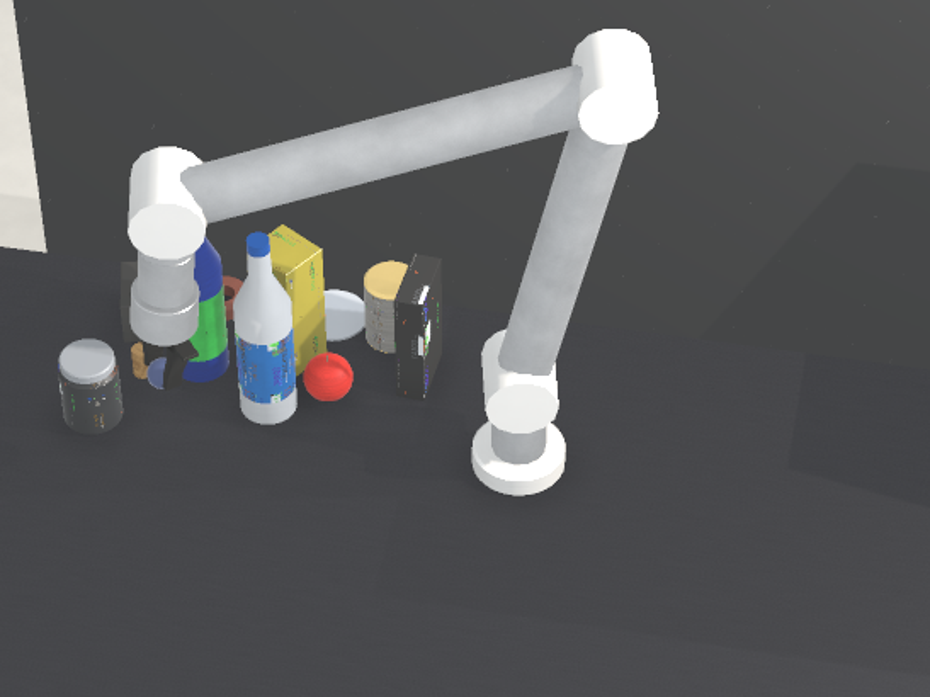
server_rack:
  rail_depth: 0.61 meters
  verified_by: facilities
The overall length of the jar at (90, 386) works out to 0.12 meters.
